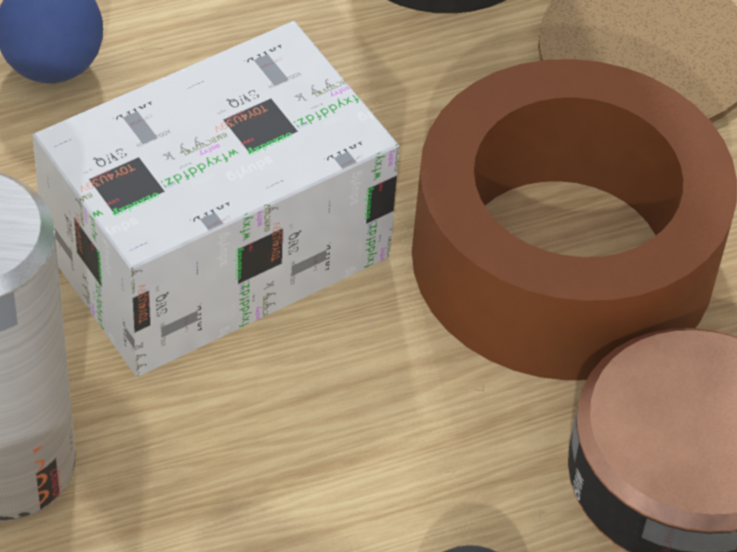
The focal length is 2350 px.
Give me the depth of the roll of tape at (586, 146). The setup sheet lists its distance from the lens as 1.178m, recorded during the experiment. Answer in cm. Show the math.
Distance ≈ 117.8 cm (as stated)
No estimate is needed, so the answer is 117.8 cm.
